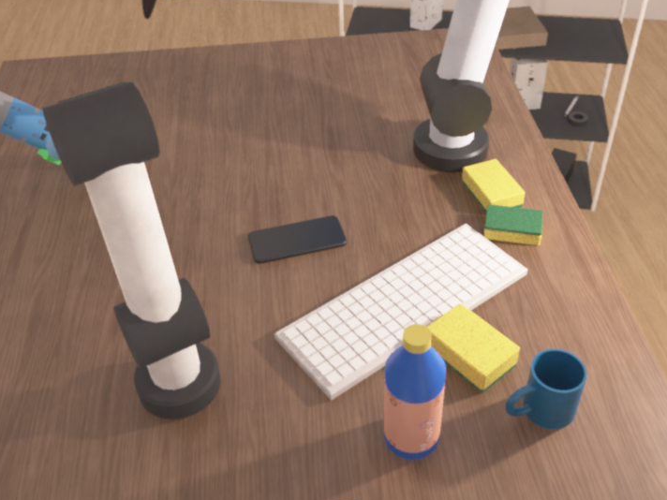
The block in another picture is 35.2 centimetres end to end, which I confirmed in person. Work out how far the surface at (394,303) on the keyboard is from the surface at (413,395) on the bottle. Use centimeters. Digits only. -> 26.2
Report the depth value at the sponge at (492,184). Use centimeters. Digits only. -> 123.6
